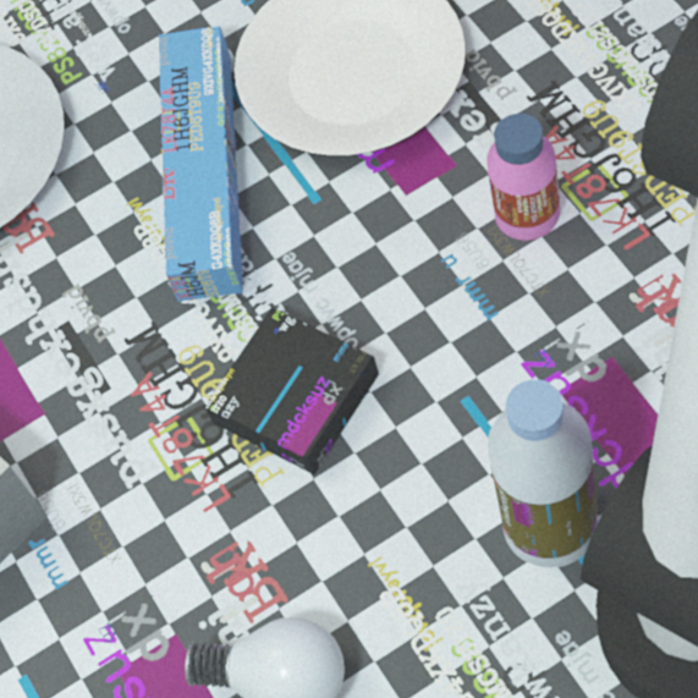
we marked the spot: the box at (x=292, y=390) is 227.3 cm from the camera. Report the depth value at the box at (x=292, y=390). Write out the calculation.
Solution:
Distance from the camera ≈ 227.3 cm (your figure)
Answer: 227.3 cm
